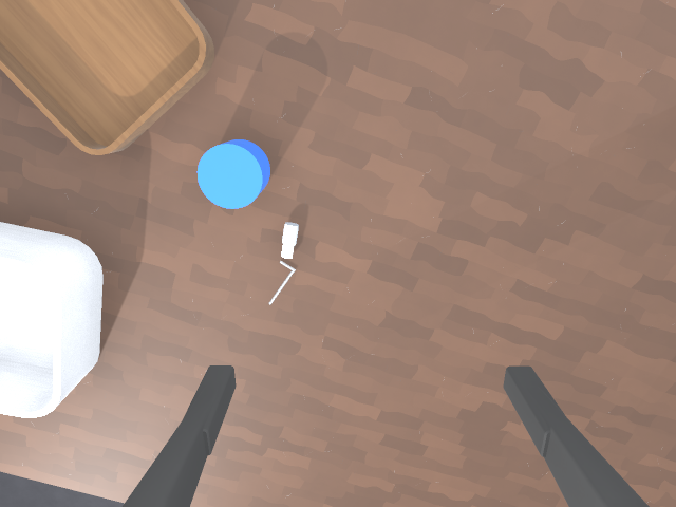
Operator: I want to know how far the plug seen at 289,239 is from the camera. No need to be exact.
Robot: Around 17 in
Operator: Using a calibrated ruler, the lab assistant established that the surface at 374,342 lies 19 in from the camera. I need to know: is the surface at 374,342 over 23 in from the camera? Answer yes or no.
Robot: No
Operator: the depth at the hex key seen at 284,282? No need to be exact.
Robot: Around 18 in
